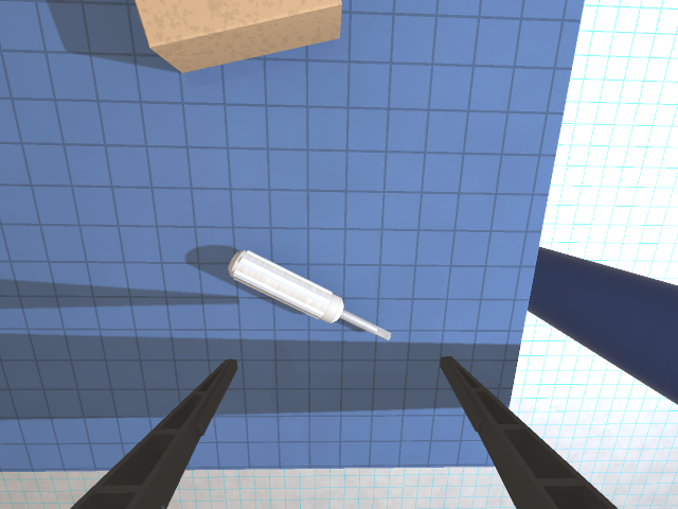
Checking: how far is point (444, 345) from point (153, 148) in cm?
21.2 cm

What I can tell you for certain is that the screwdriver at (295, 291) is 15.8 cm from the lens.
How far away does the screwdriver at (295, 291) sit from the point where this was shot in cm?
15.8 cm

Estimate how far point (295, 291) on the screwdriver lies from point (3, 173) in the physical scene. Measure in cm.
17.4 cm

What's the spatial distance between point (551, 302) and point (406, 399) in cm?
23.5 cm

